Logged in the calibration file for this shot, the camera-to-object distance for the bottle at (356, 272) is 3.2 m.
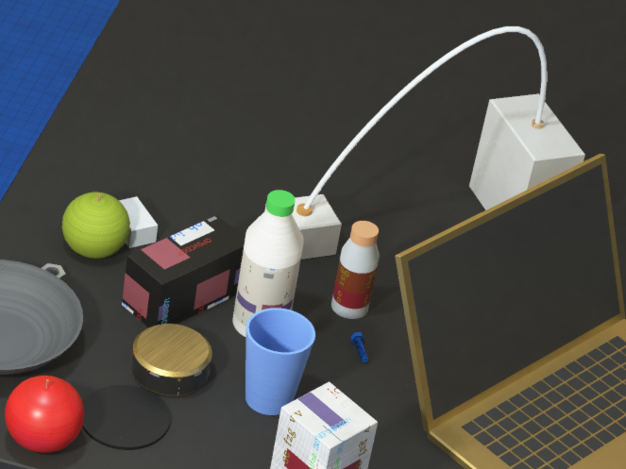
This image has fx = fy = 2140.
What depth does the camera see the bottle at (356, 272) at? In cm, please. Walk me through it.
Distance from the camera ≈ 320.0 cm (as stated)
There's nothing to calculate: the depth is 320.0 cm.
